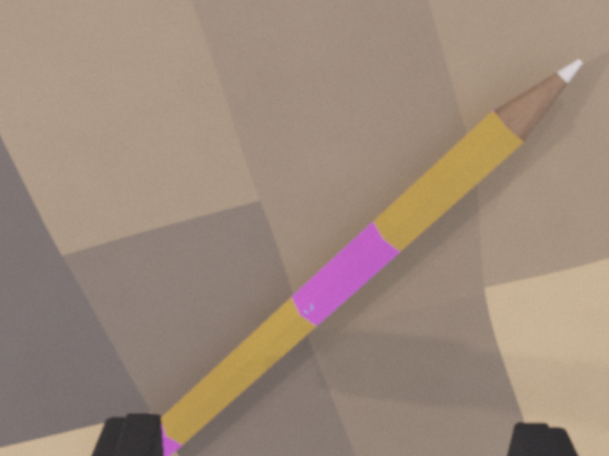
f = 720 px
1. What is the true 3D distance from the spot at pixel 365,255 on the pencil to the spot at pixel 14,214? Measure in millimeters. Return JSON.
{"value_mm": 70}
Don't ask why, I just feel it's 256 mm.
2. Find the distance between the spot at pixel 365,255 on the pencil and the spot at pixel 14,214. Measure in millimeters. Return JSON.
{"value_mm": 70}
